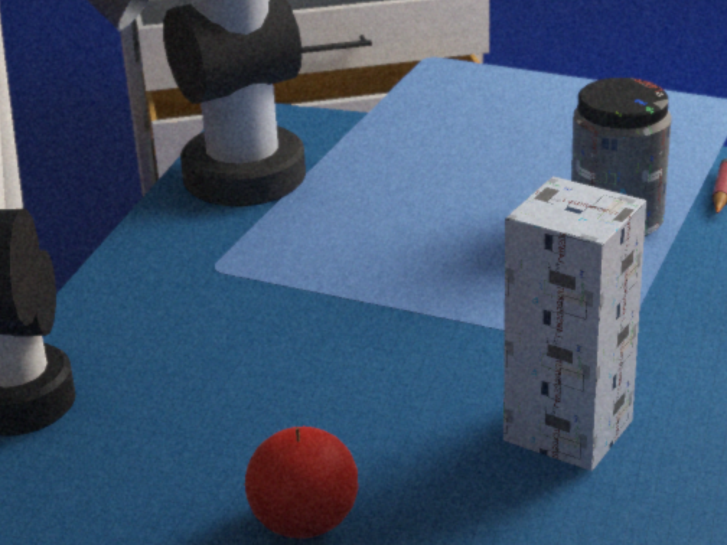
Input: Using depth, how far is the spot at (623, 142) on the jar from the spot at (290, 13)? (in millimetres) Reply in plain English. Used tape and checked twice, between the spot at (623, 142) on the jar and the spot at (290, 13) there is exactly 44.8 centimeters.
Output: The direct distance between the spot at (623, 142) on the jar and the spot at (290, 13) works out to 448 mm.
